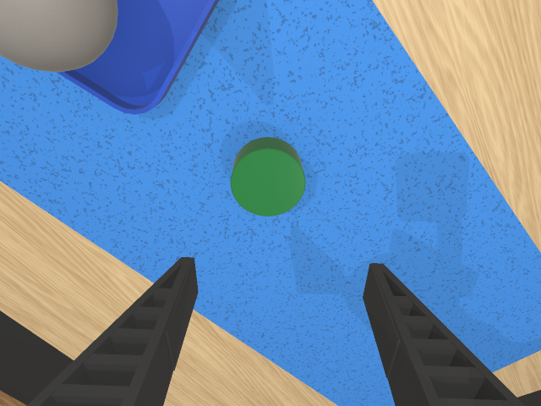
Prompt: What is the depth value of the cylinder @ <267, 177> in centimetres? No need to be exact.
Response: 18

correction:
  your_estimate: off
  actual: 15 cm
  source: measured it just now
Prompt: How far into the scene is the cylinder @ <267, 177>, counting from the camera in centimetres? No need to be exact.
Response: 15

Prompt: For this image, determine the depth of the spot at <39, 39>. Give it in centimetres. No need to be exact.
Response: 10

